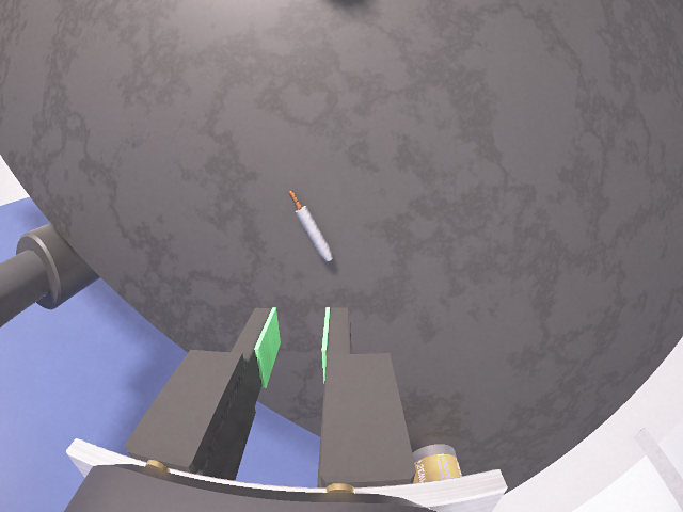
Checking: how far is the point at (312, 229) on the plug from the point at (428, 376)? About 6.7 inches.
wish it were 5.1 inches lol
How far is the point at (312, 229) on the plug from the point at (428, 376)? About 6.7 inches.
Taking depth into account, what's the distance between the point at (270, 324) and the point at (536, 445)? About 16.6 inches.
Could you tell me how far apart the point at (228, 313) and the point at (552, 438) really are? About 17.3 inches.
